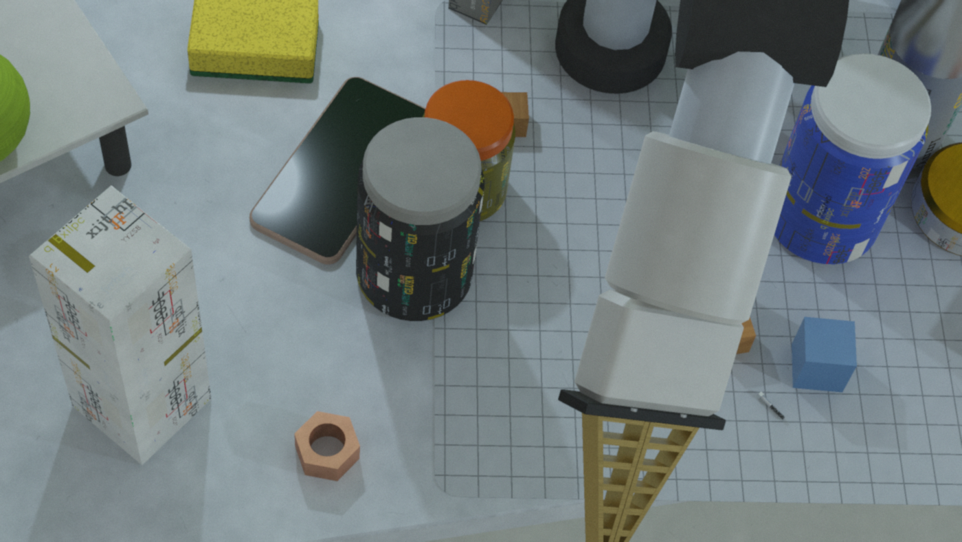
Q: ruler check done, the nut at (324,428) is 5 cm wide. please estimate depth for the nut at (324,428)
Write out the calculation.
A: Physical size ≈ 5.0 cm (as stated)
Edges: (298, 456), (356, 436)
Size in the image = √((356 - 298)² + (456 - 436)²) = 61 px
Focal length ≈ 1780 px
Distance = focal length · physical size / size in the image = 1780 · 5.0 / 61 = 145.9 cm
